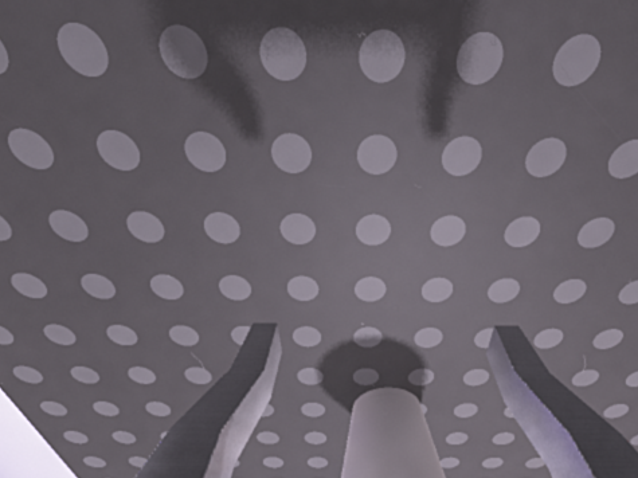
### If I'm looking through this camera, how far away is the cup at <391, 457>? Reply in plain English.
It's 22.1 centimetres away.

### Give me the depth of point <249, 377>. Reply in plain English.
Around 10.9 centimetres.

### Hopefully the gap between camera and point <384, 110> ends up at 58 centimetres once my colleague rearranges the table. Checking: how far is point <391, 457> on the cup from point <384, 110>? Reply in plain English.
Around 20.8 centimetres, point to point.

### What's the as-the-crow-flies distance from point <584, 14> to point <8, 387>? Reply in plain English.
They're about 44.4 centimetres apart.

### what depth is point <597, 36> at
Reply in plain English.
15.2 centimetres or so.

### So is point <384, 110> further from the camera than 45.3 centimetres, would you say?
no

